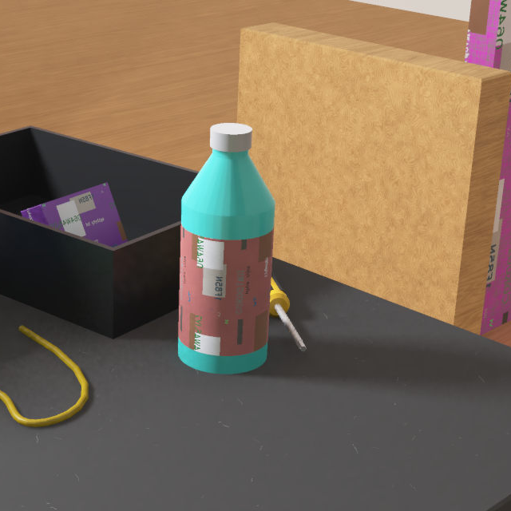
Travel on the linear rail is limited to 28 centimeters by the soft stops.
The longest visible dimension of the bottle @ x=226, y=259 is 18.5 centimeters.
